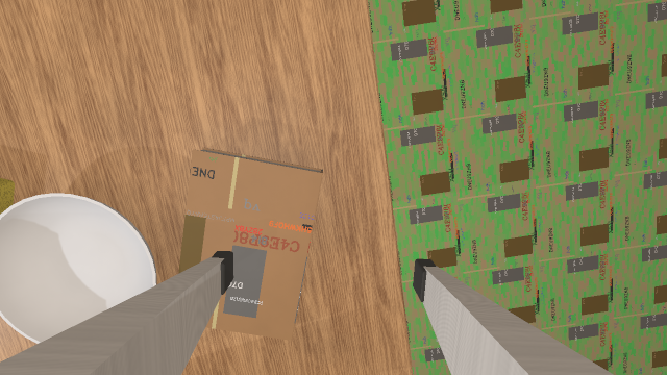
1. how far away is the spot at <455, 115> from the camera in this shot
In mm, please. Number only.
1206
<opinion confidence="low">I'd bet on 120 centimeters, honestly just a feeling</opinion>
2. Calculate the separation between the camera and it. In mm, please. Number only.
1206
